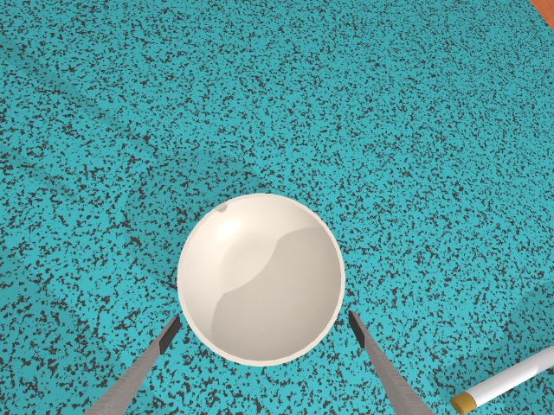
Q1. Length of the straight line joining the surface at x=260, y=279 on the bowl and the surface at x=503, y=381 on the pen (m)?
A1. roughly 0.196 m

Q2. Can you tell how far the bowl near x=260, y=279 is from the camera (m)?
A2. 0.21 m.

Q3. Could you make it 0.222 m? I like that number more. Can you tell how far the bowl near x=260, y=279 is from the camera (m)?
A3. Somewhere near 0.21 m.

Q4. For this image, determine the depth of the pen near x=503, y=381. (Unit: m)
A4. Estimated at 0.207 m.

